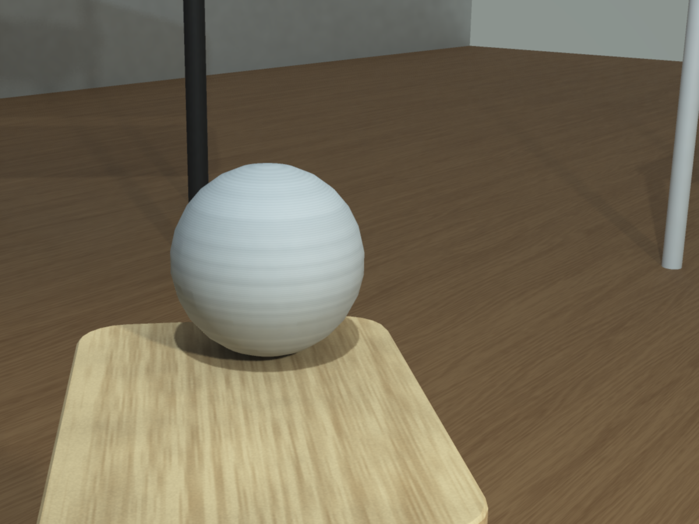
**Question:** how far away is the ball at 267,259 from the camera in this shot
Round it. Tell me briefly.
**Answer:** Close to 0.33 meters.

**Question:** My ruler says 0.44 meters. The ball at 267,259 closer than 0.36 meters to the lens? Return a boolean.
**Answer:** False

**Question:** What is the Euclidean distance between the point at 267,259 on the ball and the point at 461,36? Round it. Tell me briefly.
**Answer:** Straight line: 6.45 meters.

